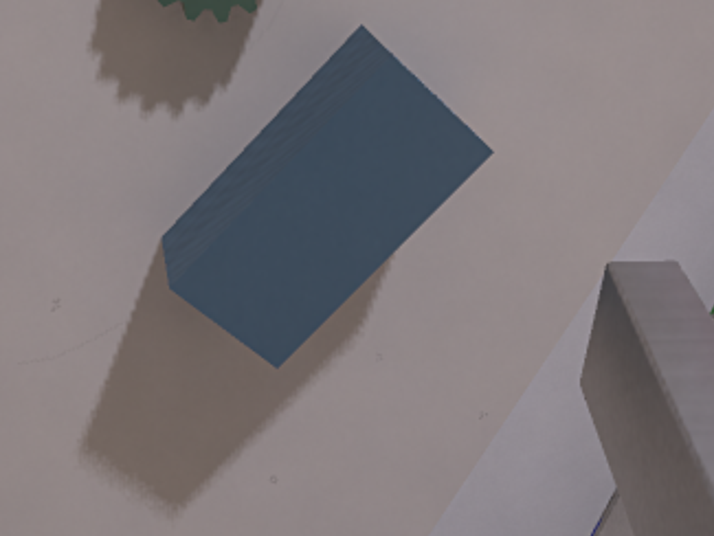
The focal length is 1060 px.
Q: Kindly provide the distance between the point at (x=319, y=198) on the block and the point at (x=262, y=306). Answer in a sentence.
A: They're about 0.026 m apart.
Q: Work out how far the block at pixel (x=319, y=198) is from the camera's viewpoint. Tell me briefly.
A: Approximately 0.213 m.
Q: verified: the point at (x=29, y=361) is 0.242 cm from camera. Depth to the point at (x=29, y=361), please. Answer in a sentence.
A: It looks closer to 0.242 m, so I'd double-check that 0.242 cm.
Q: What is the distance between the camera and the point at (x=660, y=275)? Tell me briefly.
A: Around 0.145 m.
